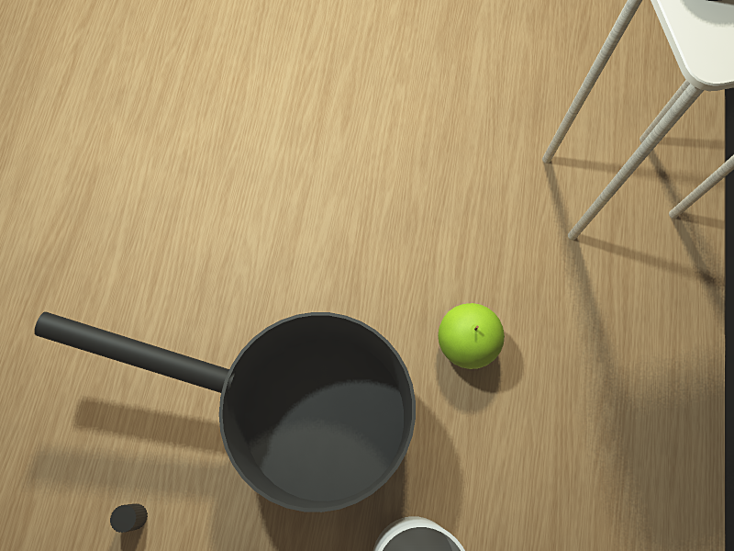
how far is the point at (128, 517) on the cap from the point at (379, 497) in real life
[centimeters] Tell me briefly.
Just about 23.3 cm.

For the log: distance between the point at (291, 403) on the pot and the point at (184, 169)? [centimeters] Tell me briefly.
Estimated: 29.3 cm.

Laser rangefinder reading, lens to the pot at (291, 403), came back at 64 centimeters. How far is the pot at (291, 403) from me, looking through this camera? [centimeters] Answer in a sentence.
It's 64 cm, as stated.

